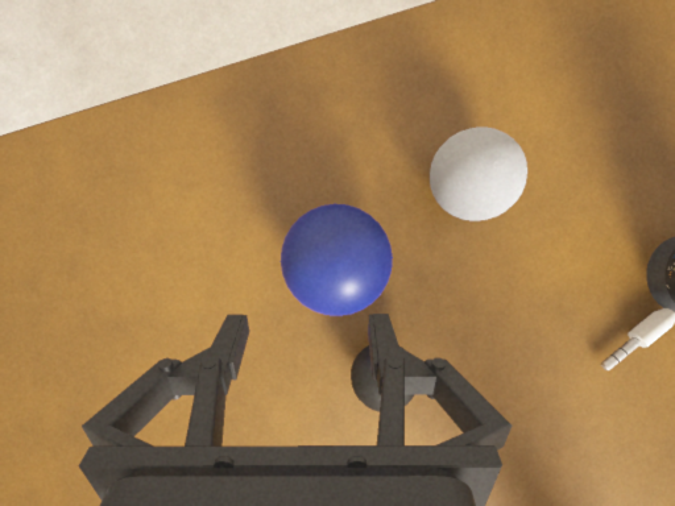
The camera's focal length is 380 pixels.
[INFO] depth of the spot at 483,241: 265 mm
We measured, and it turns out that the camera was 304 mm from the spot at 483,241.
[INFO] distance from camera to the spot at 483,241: 304 mm
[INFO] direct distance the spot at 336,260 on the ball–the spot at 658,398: 294 mm
